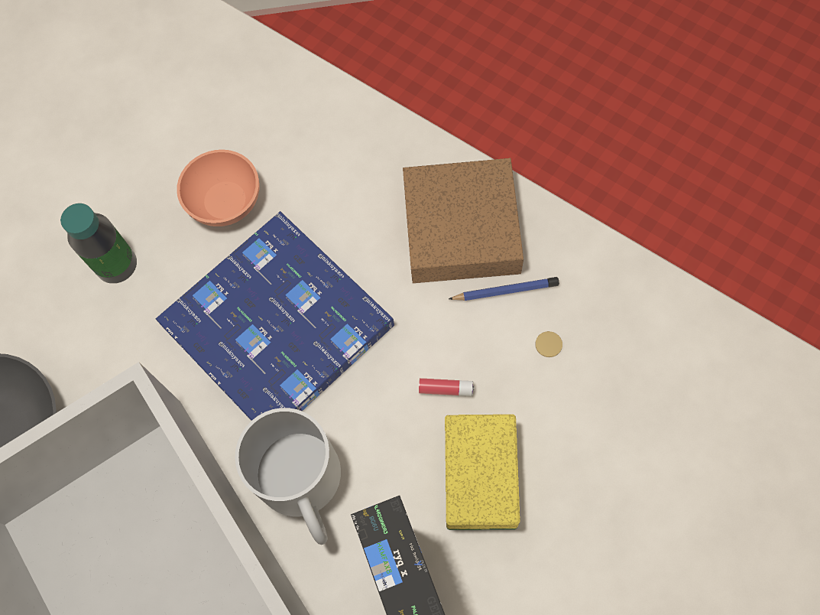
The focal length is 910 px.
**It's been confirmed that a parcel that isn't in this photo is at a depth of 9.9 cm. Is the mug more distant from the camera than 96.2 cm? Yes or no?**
No

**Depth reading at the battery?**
83.9 cm

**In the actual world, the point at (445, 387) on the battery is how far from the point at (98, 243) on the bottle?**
34.5 cm

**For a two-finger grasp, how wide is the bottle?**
4.1 cm

